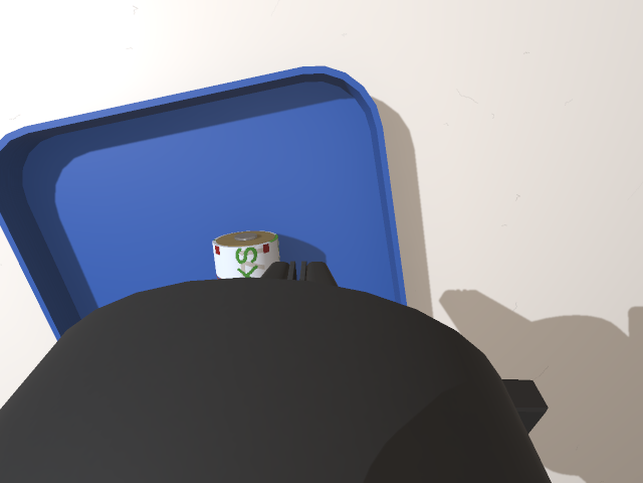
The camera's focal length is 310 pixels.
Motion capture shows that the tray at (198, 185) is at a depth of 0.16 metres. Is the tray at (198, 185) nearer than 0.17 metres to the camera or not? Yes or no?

Yes.

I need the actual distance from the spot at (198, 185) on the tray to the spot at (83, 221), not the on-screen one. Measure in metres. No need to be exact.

0.06

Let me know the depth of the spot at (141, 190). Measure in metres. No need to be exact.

0.16

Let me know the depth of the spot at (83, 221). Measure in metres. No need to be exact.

0.16

